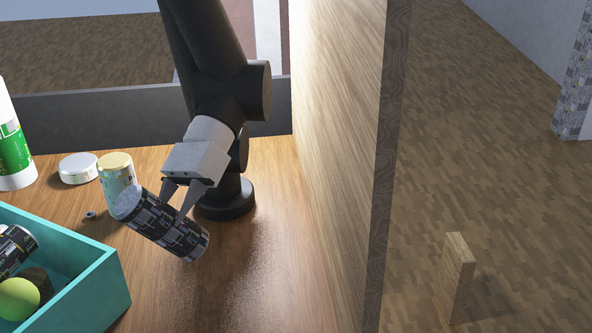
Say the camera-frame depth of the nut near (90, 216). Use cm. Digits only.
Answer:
102.7
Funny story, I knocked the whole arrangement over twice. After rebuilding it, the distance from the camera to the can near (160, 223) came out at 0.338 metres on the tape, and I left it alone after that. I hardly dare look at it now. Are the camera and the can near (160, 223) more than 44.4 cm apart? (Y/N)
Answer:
N
